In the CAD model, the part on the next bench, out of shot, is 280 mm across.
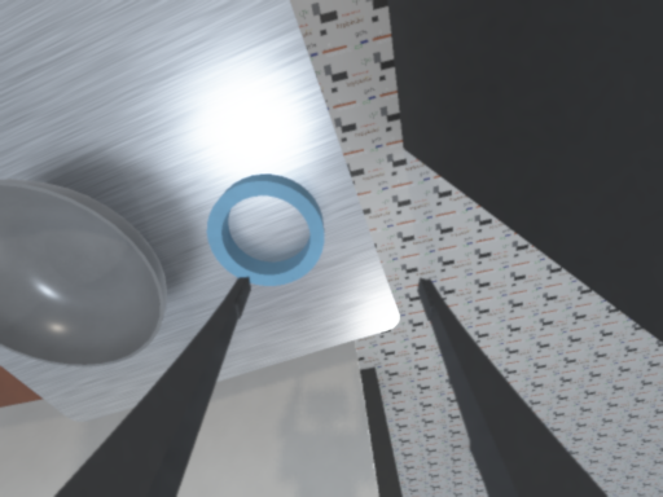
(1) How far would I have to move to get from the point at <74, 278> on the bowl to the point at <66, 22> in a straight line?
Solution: 216 mm.
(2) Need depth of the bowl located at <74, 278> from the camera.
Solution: 302 mm.
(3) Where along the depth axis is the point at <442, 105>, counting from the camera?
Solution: 692 mm.
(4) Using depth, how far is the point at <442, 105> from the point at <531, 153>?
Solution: 334 mm.
